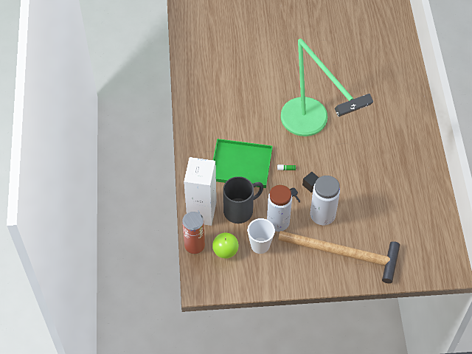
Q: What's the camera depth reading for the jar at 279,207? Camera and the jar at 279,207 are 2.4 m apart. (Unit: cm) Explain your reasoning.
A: Depth = 240.0 cm (from the question)
So the depth is 240.0 cm.
